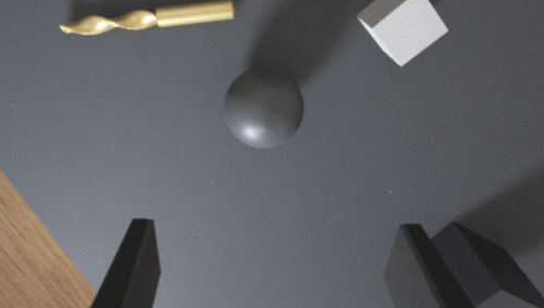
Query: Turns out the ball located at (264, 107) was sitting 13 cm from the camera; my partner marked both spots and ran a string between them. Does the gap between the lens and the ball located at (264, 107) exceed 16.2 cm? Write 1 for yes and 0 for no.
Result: 0
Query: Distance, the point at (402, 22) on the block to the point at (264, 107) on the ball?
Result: I get 5.6 cm.
